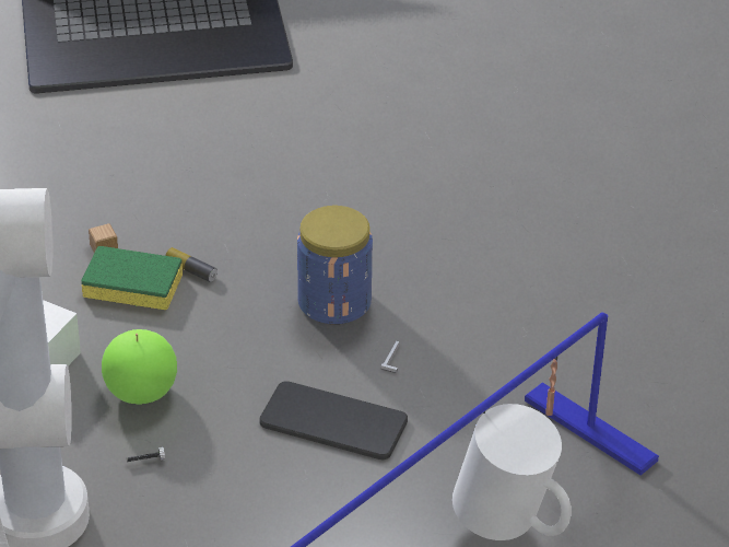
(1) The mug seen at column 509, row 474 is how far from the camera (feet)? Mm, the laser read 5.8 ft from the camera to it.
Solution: 5.8 ft, as you mentioned.
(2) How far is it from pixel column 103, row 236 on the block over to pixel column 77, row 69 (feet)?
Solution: I get 1.1 ft.
